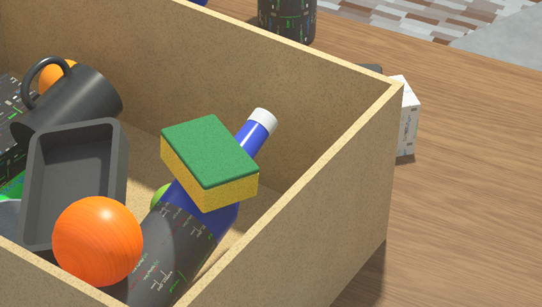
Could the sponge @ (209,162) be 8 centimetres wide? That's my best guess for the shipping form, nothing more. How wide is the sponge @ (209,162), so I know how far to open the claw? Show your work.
Distance from the camera ≈ 100.9 cm
Opposite edges: (180, 183), (236, 141)
Apparent size = √((236 − 180)² + (183 − 141)²) = 70 px
Focal length ≈ 1030 px
Actual size = distance from the camera × apparent size / focal length = 100.9 × 70 / 1030 = 6.9 cm
